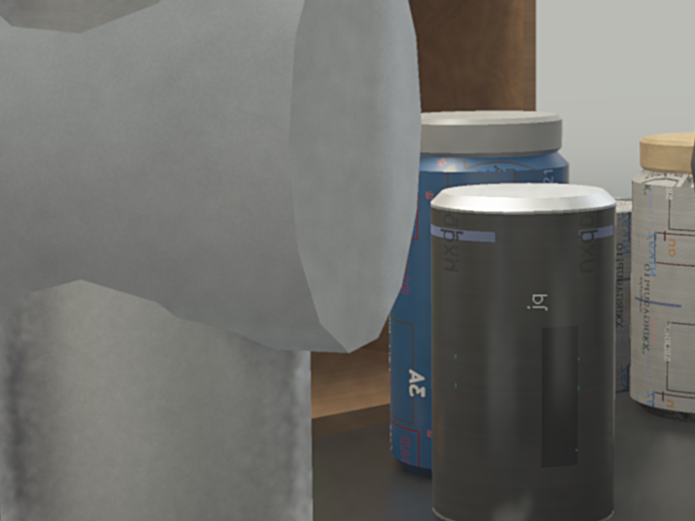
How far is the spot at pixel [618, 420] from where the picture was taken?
roughly 34 inches
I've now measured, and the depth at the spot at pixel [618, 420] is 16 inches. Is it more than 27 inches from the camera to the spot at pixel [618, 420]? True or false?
false
